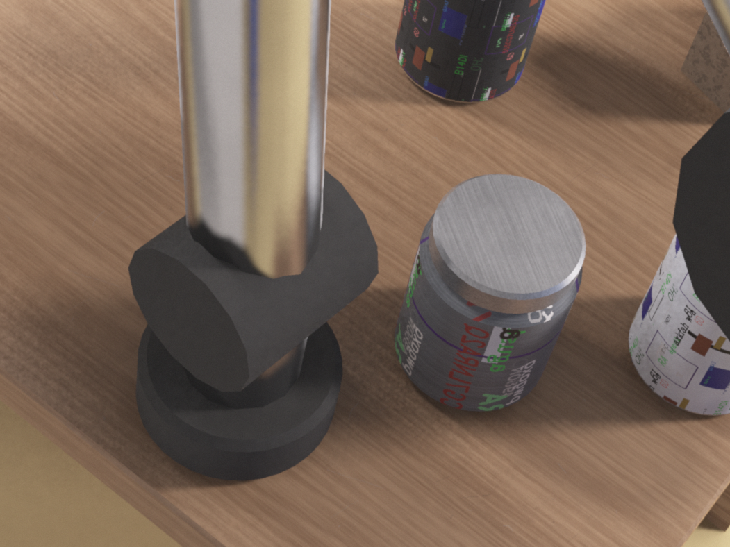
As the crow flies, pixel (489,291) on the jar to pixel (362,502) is 12 centimeters.
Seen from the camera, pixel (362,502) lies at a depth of 75.7 centimeters.
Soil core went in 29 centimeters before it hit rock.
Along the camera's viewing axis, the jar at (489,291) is 71.4 centimeters out.
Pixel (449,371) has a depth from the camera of 76.5 centimeters.
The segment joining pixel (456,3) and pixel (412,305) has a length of 17.7 centimeters.
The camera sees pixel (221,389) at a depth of 69.1 centimeters.
